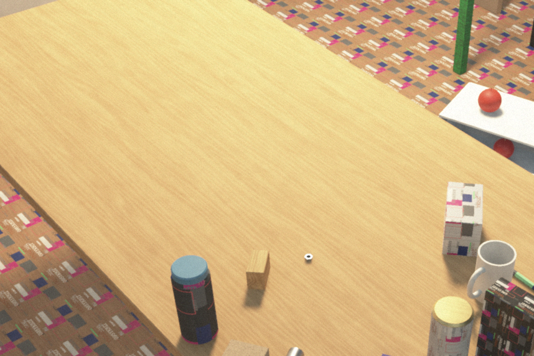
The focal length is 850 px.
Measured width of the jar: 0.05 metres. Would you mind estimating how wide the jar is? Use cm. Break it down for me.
Real size = 5.0 cm (as stated)
So the width is 5.0 cm.
